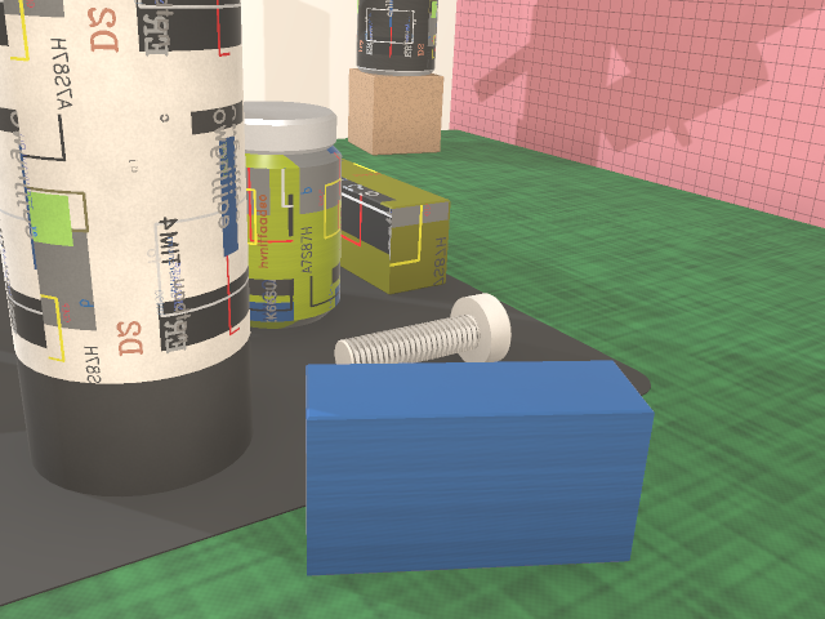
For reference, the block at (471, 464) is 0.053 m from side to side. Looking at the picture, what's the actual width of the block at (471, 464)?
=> 0.053 m.
